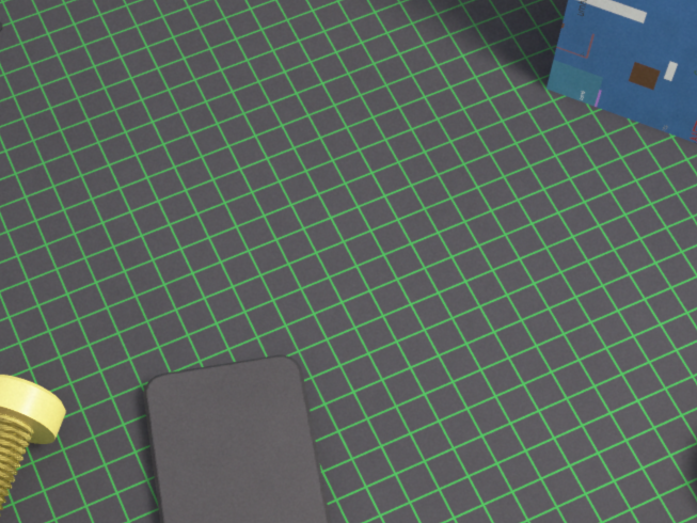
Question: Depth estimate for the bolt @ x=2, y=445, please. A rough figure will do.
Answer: approximately 0.61 m

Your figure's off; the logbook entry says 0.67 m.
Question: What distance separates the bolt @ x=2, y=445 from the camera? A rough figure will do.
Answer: 0.67 m

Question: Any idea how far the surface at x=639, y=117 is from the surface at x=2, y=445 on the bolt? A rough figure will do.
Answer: approximately 0.36 m

